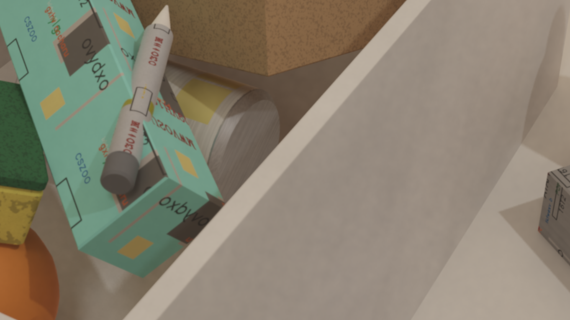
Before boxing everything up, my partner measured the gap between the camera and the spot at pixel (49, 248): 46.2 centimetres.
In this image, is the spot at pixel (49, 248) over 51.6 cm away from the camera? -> No
